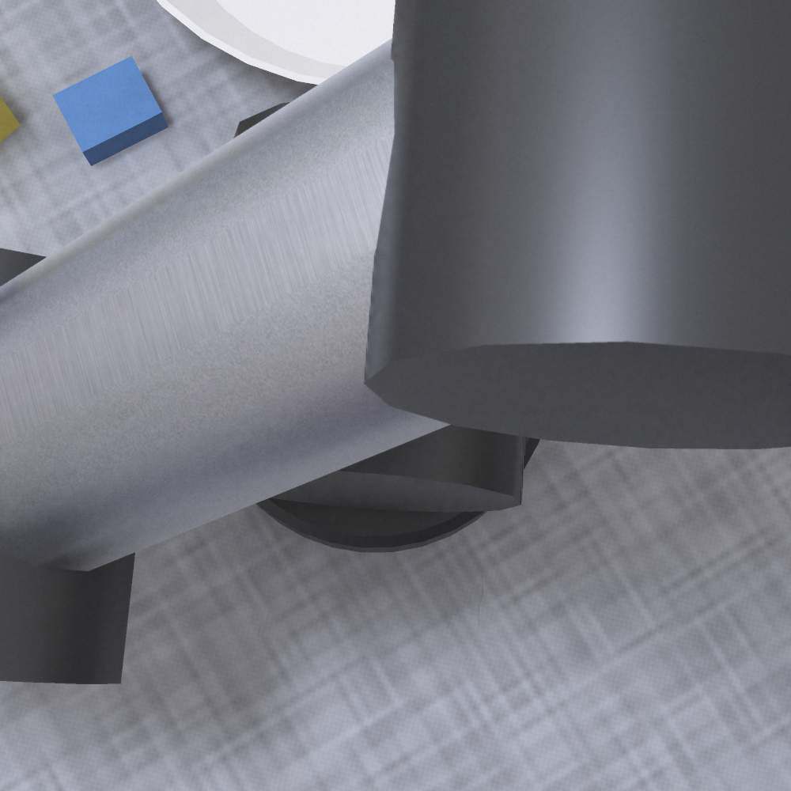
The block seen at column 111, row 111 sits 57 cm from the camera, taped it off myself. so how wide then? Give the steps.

Distance from the camera = 57.0 cm (your figure)
Endpoints: (71, 130), (150, 91)
Apparent span = √((150 - 71)² + (130 - 91)²) = 88 px
Focal length ≈ 1390 px
True span = distance from the camera × apparent span / focal length = 57.0 × 88 / 1390 = 3.6 cm
